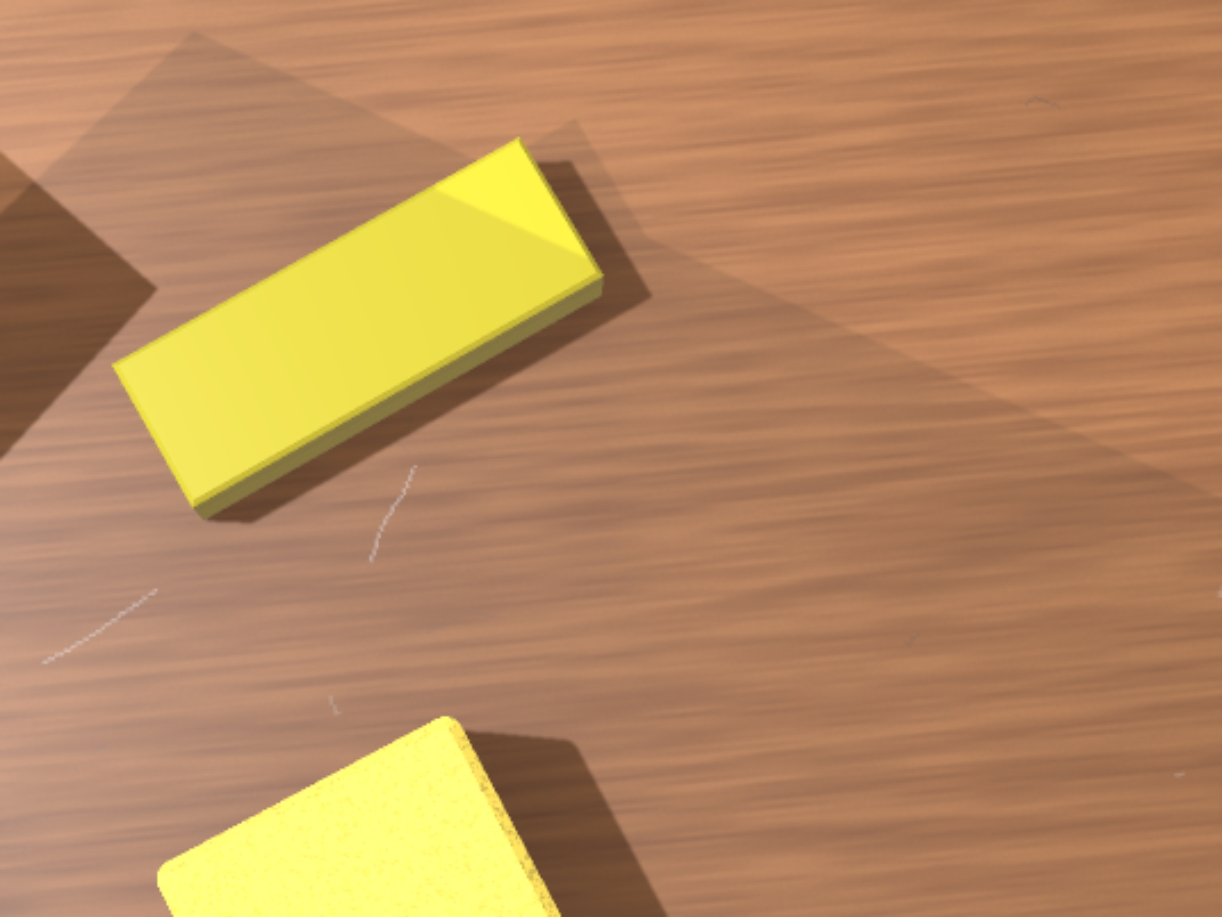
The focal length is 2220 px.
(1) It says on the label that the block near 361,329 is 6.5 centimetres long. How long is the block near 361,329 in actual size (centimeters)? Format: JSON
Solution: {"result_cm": 6.5}
